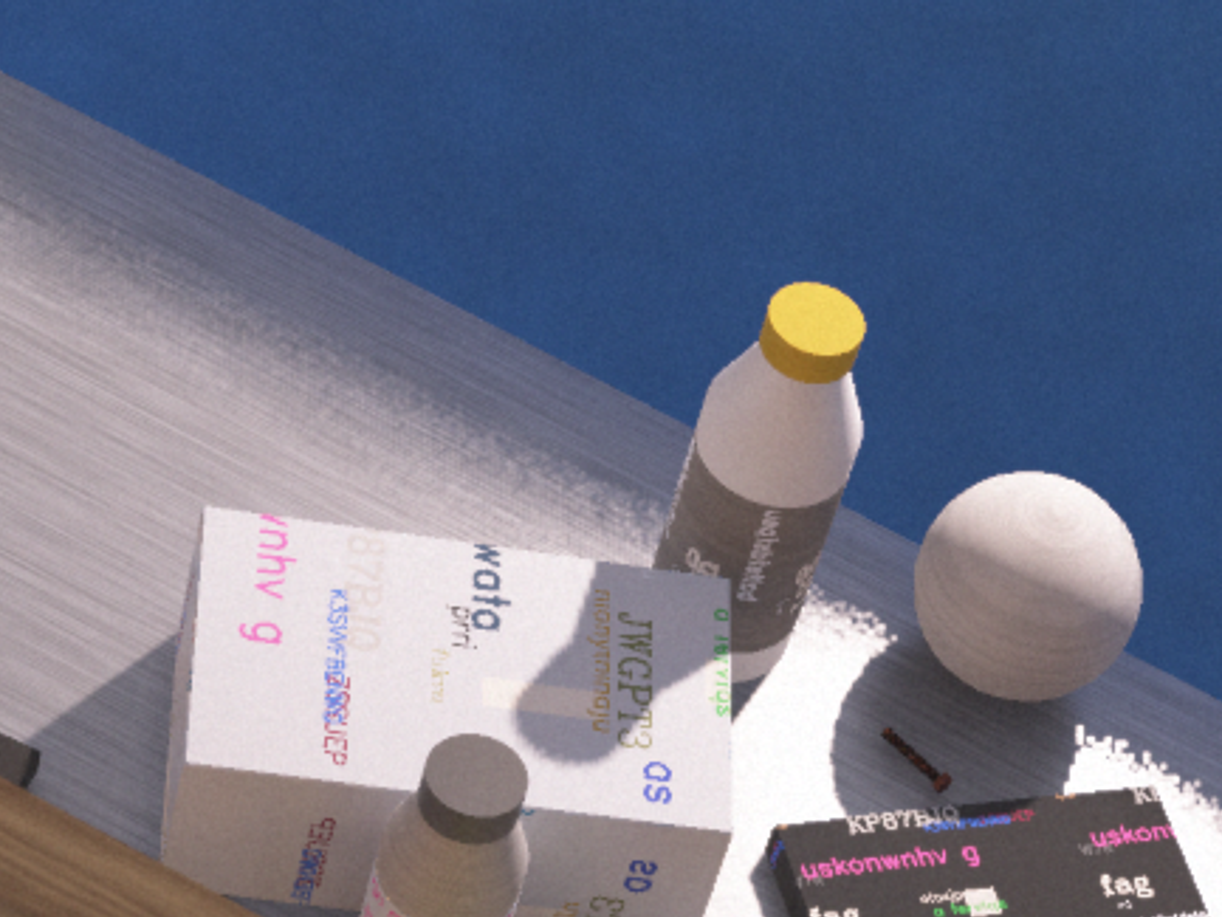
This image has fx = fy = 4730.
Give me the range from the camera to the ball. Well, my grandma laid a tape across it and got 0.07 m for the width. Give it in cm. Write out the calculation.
True size ≈ 7.0 cm (from the question)
Endpoints: (915, 585), (1141, 585)
Size in the image = 1141 − 915 = 226 px
Distance from the camera = focal length × true size ÷ size in the image = 4730 × 7.0 ÷ 226 = 146.5 cm
